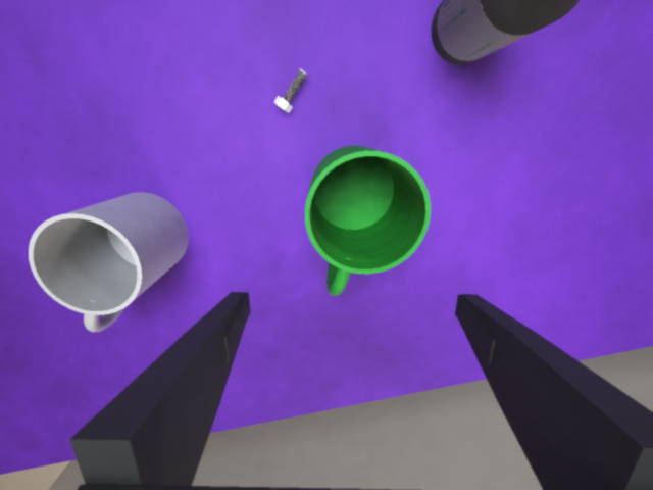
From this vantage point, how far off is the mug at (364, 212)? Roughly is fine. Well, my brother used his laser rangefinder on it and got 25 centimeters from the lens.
It's 25 centimeters, as stated.
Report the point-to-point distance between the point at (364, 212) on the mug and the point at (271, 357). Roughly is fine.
16 centimeters
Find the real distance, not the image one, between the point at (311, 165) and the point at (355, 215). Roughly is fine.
Straight line: 5 centimeters.
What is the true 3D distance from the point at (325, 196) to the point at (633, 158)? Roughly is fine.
It comes to 23 centimeters.
